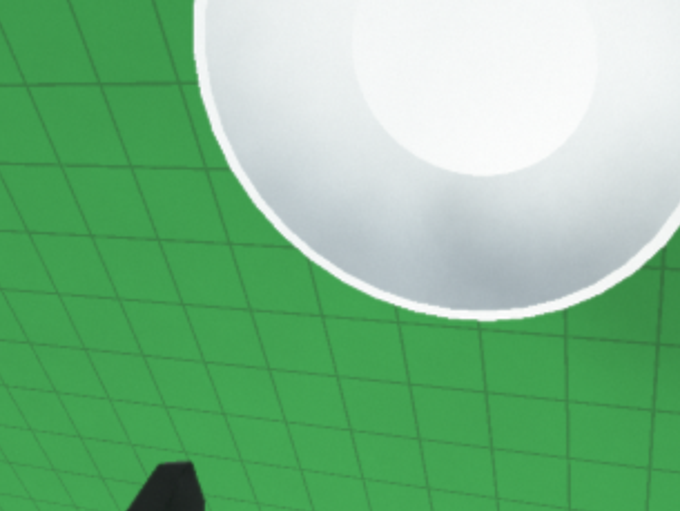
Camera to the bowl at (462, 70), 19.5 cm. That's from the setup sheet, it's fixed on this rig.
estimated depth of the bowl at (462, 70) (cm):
19.5
